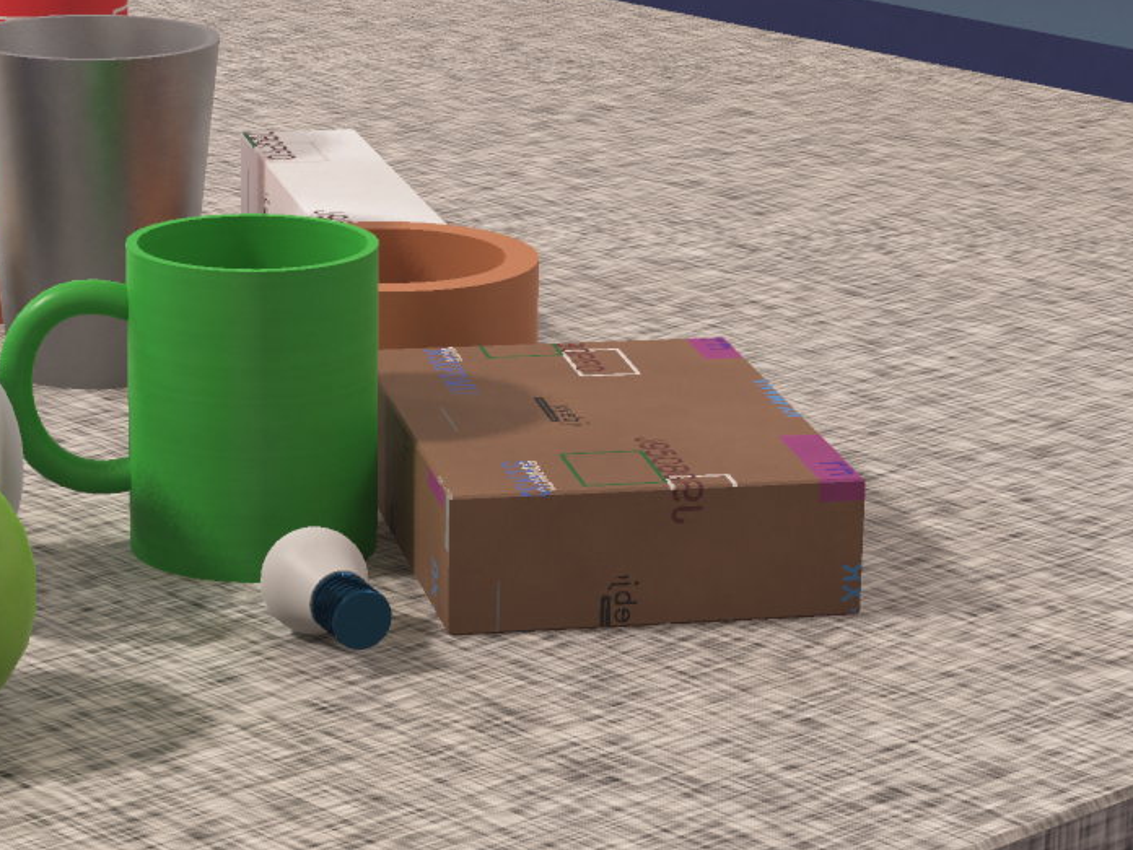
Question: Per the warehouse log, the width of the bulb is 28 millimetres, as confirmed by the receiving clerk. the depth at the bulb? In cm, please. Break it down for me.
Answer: Actual size ≈ 2.8 cm (your figure)
Edge pixels: (313, 634), (344, 538)
Apparent size = √((344 - 313)² + (634 - 538)²) = 101 px
Focal length ≈ 3820 px
Distance from the camera = focal length × actual size / apparent size = 3820 × 2.8 / 101 = 105.9 cm
